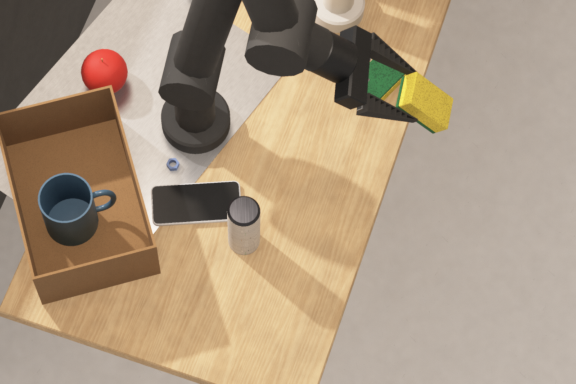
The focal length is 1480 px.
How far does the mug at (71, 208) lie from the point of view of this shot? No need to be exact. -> 8 ft
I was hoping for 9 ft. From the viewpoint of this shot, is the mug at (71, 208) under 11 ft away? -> yep
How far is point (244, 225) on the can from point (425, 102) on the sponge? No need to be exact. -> 1 ft
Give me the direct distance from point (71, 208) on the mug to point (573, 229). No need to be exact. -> 5 ft
